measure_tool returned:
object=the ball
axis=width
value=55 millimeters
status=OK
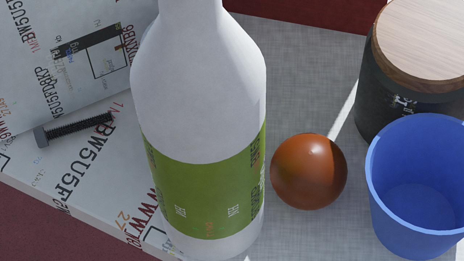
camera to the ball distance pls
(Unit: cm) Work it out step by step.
True span = 5.5 cm, as given
Endpoints: (269, 171), (347, 171)
Span in pixels = 347 - 269 = 78 px
Focal length ≈ 830 px
Distance = focal length * true span / span in pixels = 830 * 5.5 / 78 = 58.5 cm
